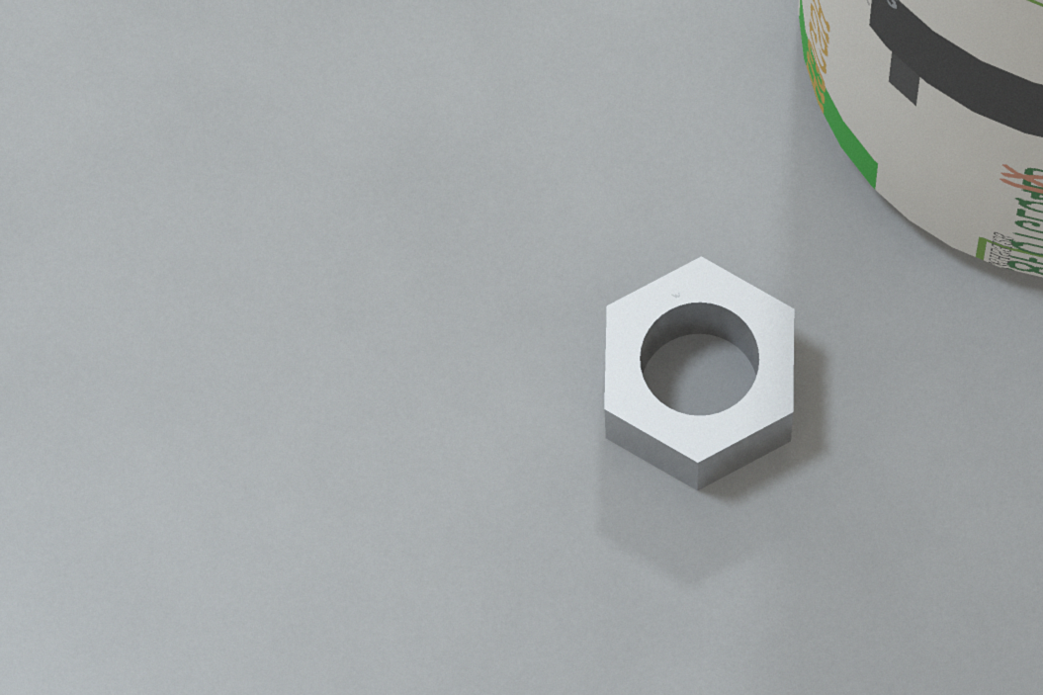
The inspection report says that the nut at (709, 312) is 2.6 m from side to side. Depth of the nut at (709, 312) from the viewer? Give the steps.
2.6 m can't be right, so I'll go by the picture.
True span ≈ 2.6 cm
Edges: (605, 371), (793, 375)
Span in pixels = √((793 − 605)² + (375 − 371)²) = 188 px
Focal length ≈ 4940 px
Distance = focal length × true span / span in pixels = 4940 × 2.6 / 188 = 68.3 cm
